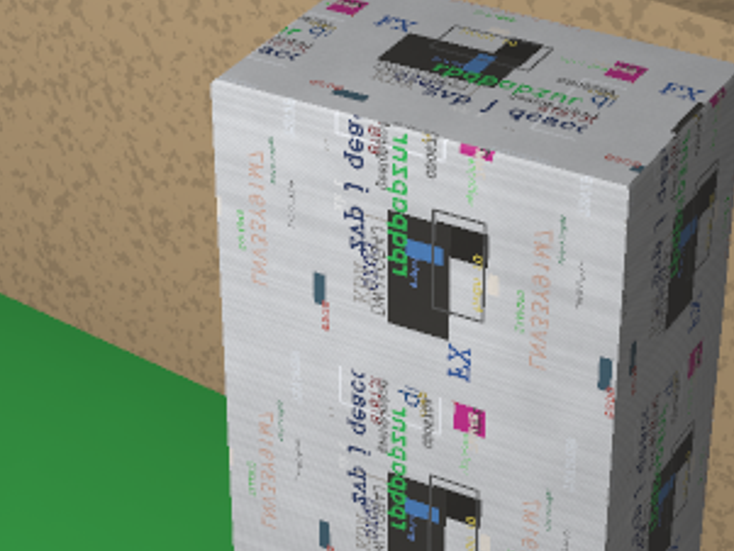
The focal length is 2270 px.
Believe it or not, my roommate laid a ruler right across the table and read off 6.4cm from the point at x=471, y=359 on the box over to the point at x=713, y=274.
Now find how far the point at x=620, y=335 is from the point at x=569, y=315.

Approximately 1.2cm

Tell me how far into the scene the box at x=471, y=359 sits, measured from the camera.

Approximately 50cm

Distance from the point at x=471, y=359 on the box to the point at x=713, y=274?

6.4cm

